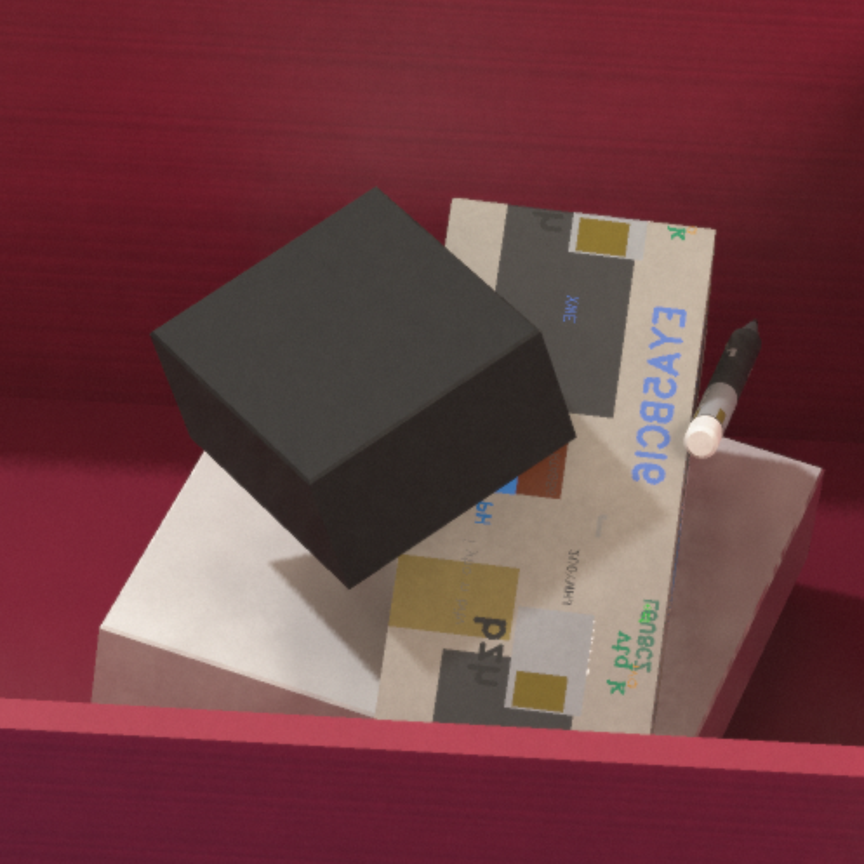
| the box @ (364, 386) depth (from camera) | 5.5 ft. |
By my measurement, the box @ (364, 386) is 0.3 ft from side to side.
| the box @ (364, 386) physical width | 0.3 ft. |
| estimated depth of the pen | 6.2 ft. |
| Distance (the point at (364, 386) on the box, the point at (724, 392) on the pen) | 0.4 ft. |
